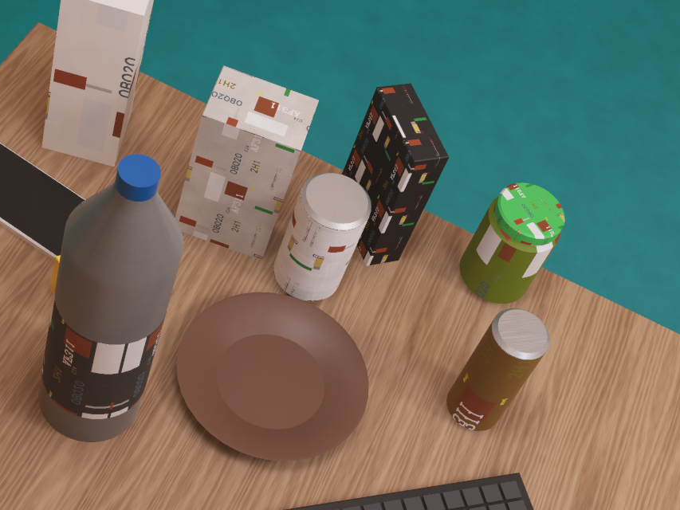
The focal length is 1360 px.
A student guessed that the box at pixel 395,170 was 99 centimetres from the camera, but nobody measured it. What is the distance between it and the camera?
126 centimetres
